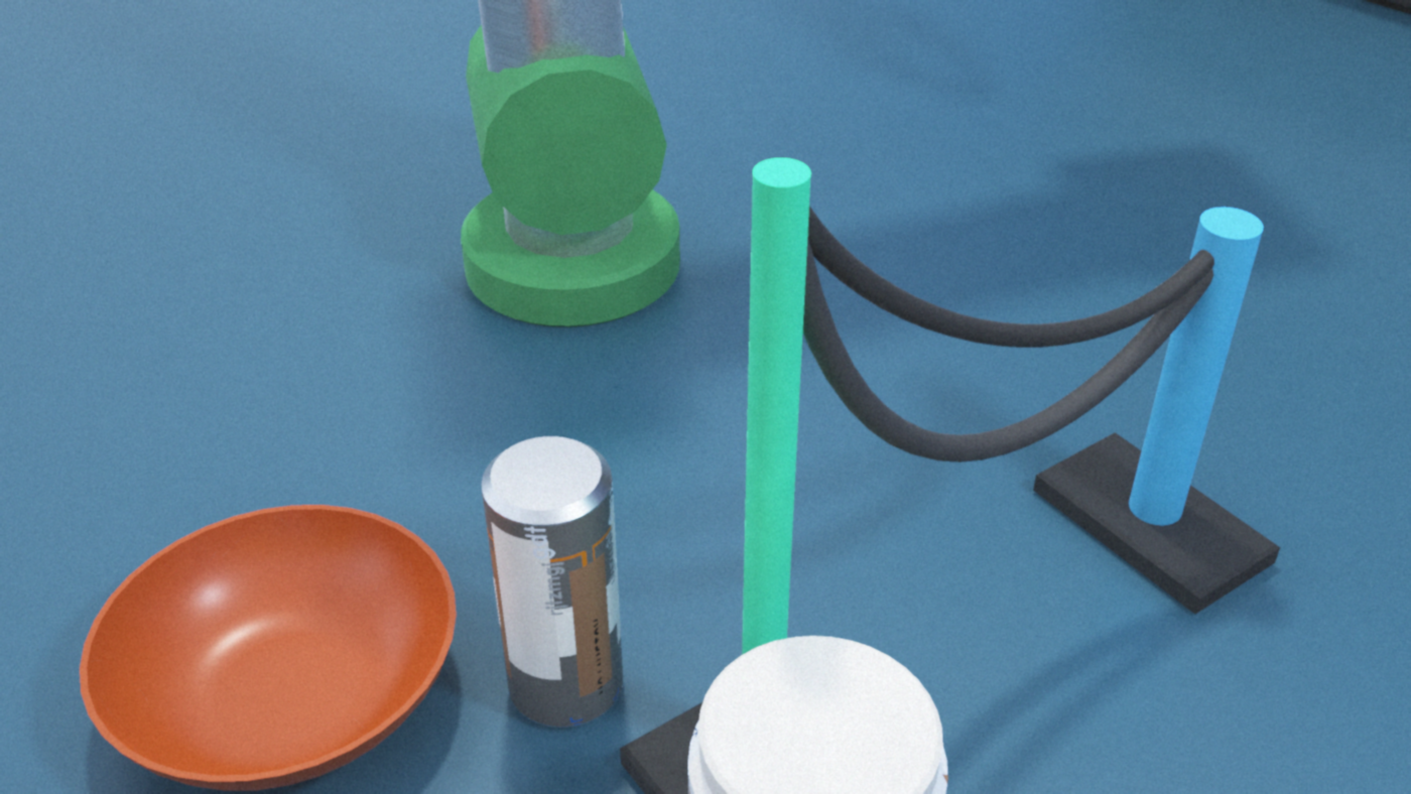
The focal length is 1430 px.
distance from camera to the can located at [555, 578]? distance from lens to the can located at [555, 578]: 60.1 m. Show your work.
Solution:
60.1 m can't be right, so I'll go by the picture.
True size ≈ 5.1 cm
Endpoints: (495, 589), (617, 574)
Size in the image = sqrt((617 - 495)^2 + (589 - 574)^2) = 123 px
Distance = focal length * true size / size in the image = 1430 * 5.1 / 123 = 59.3 cm
